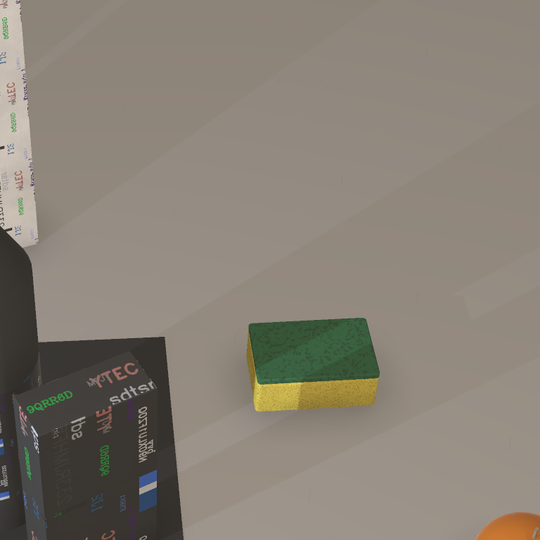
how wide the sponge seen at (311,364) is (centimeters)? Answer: 7.5 cm
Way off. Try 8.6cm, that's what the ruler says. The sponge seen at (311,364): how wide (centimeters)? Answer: 8.6 cm
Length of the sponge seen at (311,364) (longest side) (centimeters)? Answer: 12.1 cm
